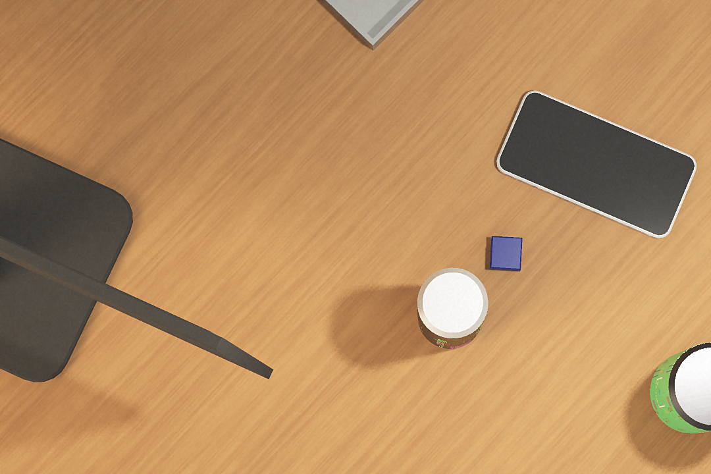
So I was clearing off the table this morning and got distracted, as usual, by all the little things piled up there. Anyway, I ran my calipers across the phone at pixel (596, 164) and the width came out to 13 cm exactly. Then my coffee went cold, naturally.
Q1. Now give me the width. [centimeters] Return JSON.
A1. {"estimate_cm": 13}

